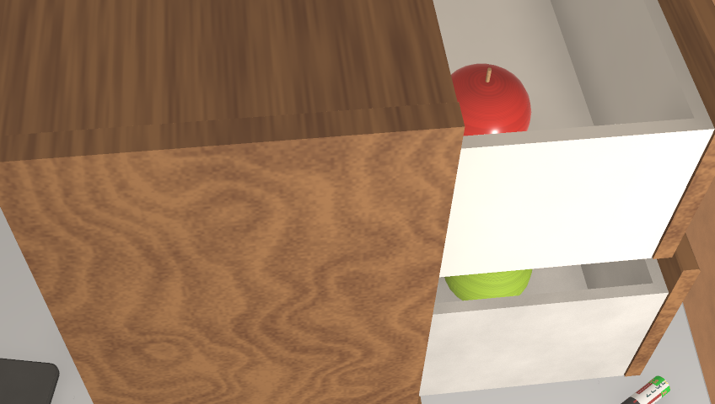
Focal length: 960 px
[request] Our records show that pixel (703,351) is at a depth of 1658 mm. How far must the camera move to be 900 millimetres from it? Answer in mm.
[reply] 758 millimetres
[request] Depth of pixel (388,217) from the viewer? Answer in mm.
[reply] 577 millimetres
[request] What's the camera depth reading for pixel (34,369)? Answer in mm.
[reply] 1096 millimetres
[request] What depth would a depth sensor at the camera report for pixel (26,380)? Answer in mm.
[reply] 1087 millimetres
